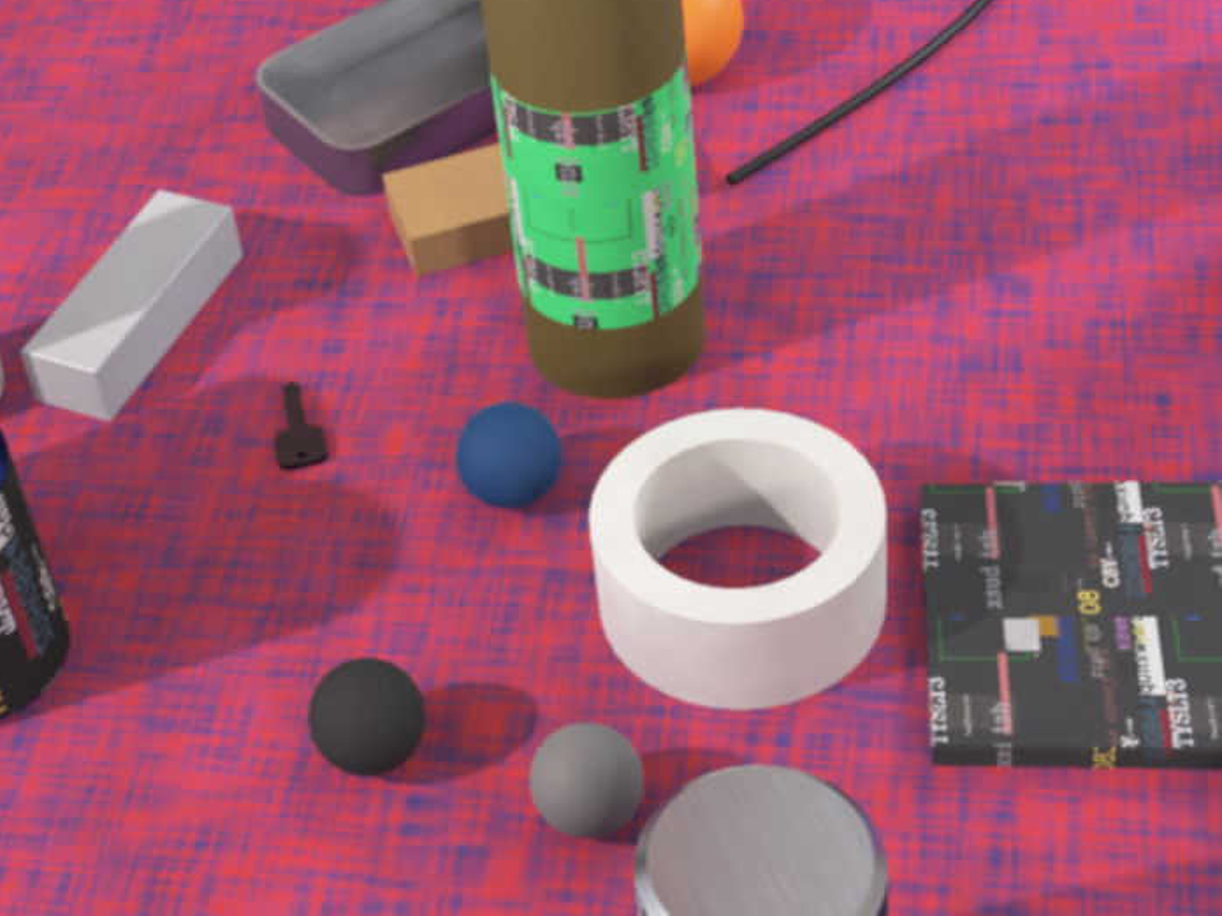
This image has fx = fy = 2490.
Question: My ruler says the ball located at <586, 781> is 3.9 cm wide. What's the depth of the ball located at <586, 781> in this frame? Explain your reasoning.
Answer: Physical size = 3.9 cm (your figure)
Opposite edges: (530, 780), (642, 780)
Size in the image = 642 - 530 = 112 px
Depth = focal length · physical size / size in the image = 2490 · 3.9 / 112 = 86.7 cm
